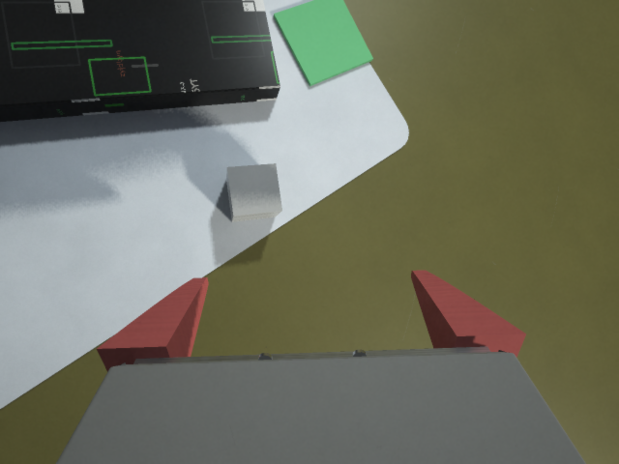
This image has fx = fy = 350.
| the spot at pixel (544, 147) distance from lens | 13 in. |
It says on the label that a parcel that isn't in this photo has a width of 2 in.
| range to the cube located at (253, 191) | 9 in. |
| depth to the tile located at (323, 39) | 11 in. |
